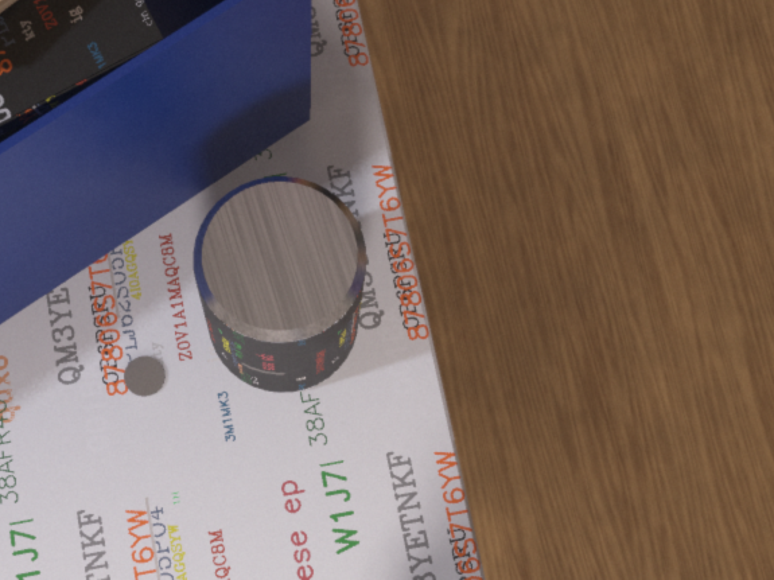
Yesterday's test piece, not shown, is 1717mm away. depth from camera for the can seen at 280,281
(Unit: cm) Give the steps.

True span ≈ 7.1 cm
Edge pixels: (194, 272), (361, 295)
Apparent span = √((361 - 194)² + (295 - 272)²) = 169 px
Focal length ≈ 1430 px
Depth = focal length × true span / apparent span = 1430 × 7.1 / 169 = 60.1 cm
